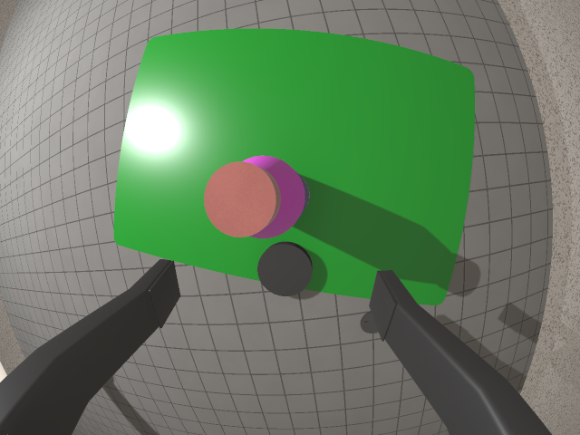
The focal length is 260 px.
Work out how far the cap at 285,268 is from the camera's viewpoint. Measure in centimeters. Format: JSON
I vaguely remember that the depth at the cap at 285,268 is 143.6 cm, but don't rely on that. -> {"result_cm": 23.6}
